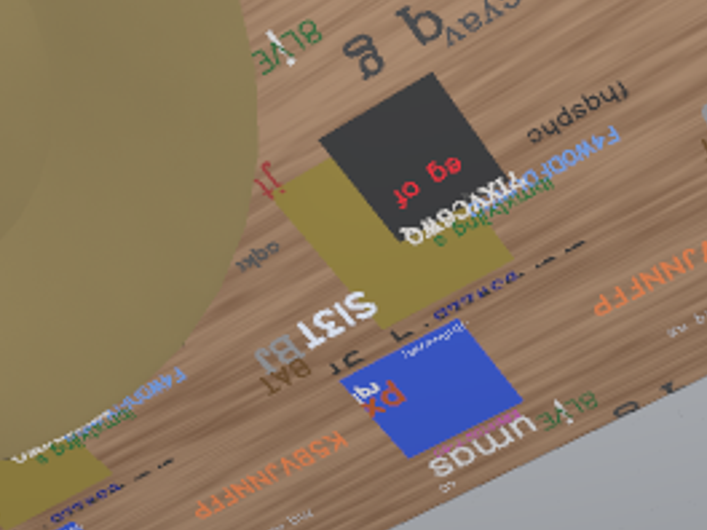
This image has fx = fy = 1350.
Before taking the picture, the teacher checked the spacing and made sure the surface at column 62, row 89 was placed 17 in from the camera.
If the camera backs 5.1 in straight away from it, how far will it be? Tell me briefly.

That would be 22.1 in.

